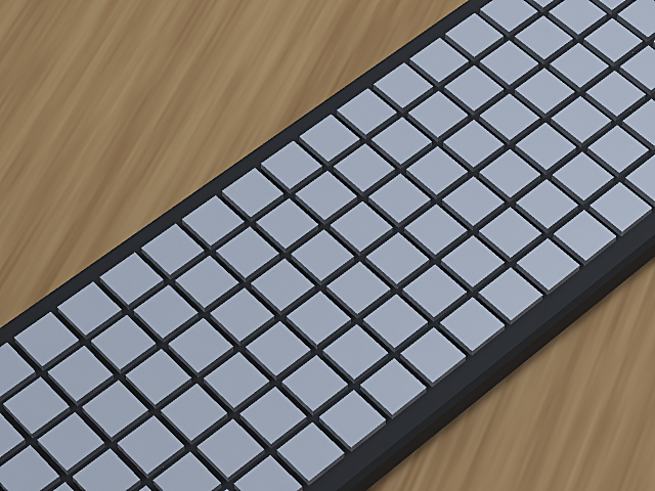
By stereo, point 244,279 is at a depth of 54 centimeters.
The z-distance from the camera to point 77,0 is 61.4 centimeters.
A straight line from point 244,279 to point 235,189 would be 2.9 centimeters long.
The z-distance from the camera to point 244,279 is 54 centimeters.
